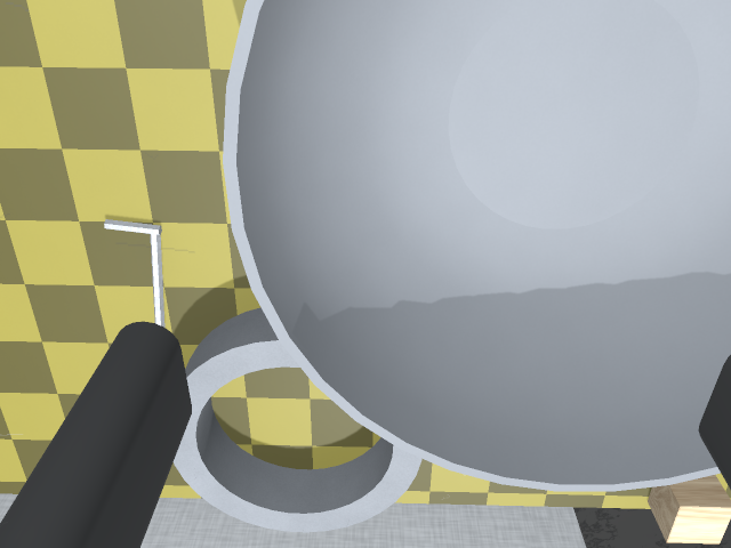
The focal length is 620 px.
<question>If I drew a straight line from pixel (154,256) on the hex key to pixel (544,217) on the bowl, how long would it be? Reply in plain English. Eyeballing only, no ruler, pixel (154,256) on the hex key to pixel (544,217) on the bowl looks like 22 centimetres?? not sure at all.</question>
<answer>13.8 centimetres</answer>
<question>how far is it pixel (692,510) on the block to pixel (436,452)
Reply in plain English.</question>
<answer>14.2 centimetres</answer>
